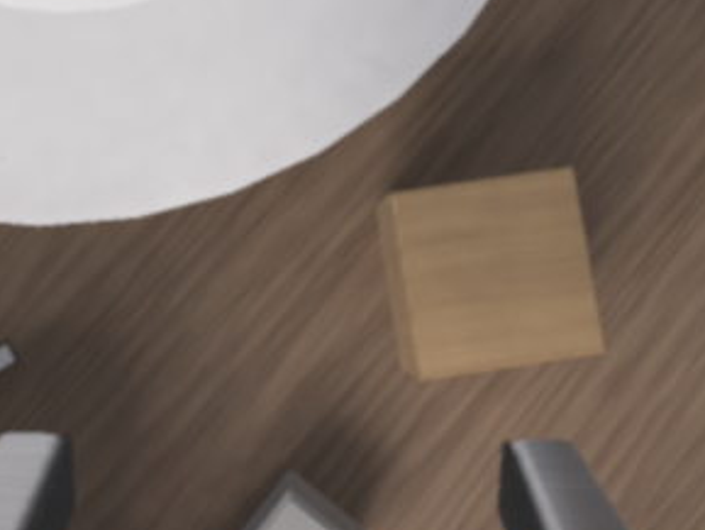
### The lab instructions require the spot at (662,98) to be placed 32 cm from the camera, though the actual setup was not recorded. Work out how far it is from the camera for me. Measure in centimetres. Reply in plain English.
The depth is 22.8 cm.

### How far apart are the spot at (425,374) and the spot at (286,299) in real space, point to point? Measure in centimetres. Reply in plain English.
4.5 cm

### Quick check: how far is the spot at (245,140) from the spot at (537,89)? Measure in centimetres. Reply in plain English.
Looks like 6.8 cm.

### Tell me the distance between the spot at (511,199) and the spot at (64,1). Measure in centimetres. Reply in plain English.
Roughly 10.7 cm.

